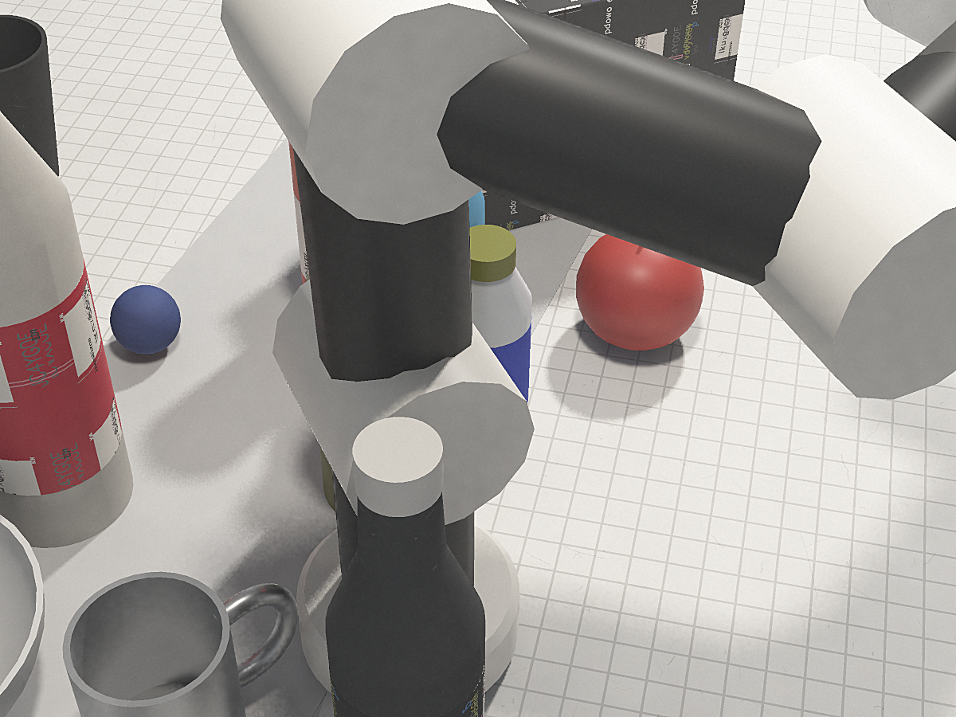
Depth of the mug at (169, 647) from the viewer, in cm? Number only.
67.5
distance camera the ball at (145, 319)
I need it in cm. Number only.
83.6
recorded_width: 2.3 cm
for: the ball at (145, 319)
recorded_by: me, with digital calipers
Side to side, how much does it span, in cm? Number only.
2.3
